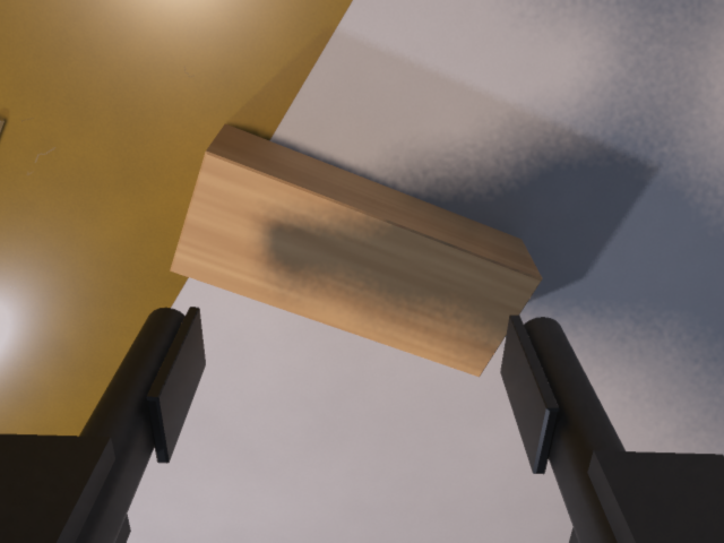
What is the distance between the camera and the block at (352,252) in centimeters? The camera is 19.6 centimetres from the block at (352,252).
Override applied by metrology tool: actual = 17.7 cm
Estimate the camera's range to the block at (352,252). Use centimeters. Depth: 17.7 centimetres.
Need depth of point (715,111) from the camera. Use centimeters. 18.6 centimetres from the camera.
